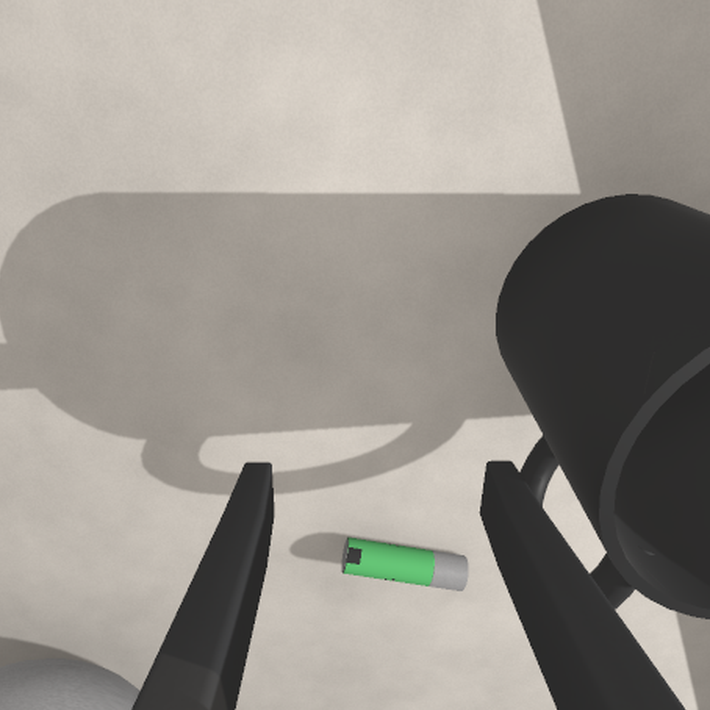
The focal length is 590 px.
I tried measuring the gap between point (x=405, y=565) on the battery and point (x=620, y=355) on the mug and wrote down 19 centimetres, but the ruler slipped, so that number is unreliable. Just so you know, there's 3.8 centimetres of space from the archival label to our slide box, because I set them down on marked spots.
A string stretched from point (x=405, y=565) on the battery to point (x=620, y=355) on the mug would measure 14.3 centimetres.
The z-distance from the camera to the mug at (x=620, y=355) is 12.1 centimetres.
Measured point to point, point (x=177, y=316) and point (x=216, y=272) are 2.1 centimetres apart.
